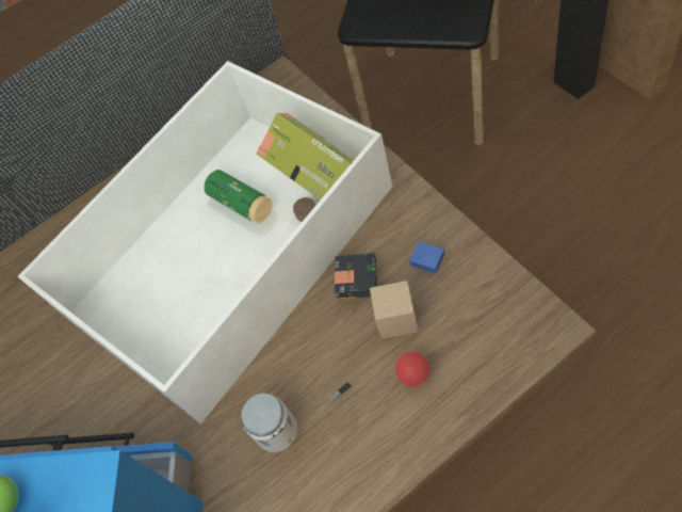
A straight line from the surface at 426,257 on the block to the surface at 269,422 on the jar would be 43 centimetres long.
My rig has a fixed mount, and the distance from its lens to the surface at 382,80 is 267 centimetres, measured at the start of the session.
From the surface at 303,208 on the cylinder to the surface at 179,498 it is 61 centimetres.
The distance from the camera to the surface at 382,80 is 267 centimetres.
